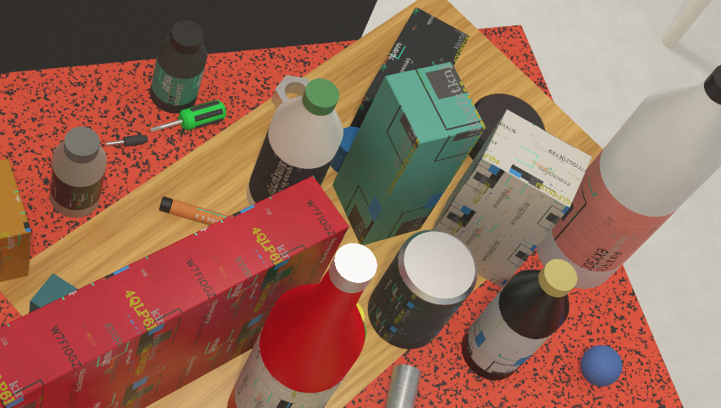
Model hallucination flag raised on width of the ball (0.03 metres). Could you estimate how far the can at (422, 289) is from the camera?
1.06 metres.
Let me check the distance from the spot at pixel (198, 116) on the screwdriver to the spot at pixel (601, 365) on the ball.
0.457 metres.
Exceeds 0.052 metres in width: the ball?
No.
